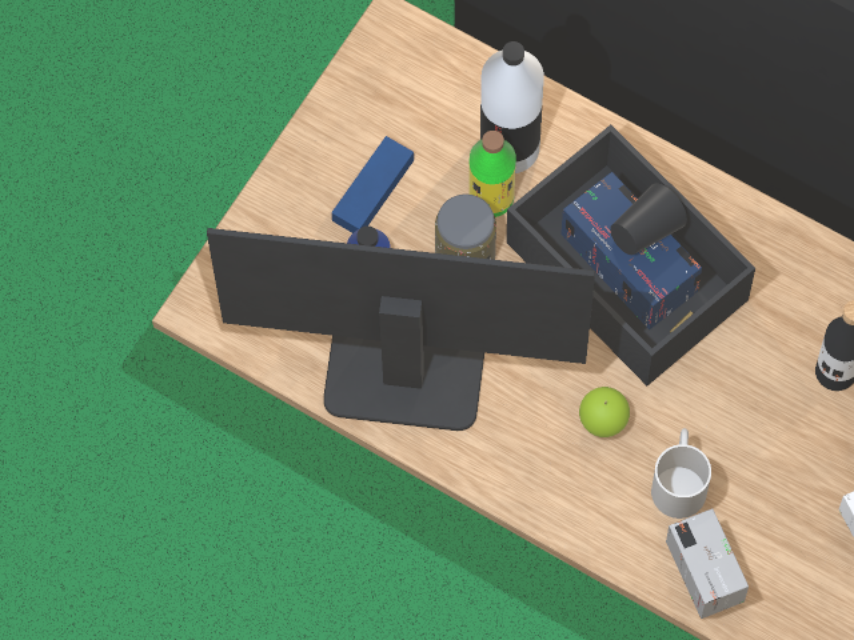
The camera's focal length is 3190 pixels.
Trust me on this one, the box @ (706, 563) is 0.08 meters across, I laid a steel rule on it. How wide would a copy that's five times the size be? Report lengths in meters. 0.4 metres
